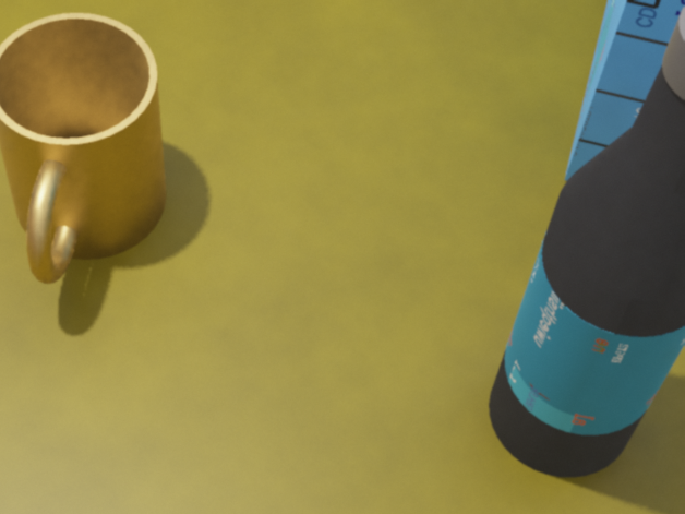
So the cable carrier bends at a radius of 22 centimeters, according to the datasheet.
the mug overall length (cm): 11
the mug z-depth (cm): 55
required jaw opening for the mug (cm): 7
